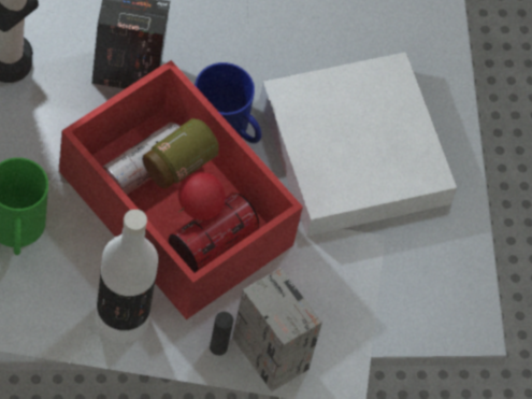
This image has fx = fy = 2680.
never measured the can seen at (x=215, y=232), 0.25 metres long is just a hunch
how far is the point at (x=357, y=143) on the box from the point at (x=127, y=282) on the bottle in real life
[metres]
My estimate is 0.48 metres.
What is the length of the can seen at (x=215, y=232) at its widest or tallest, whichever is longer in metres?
That's around 0.13 metres.
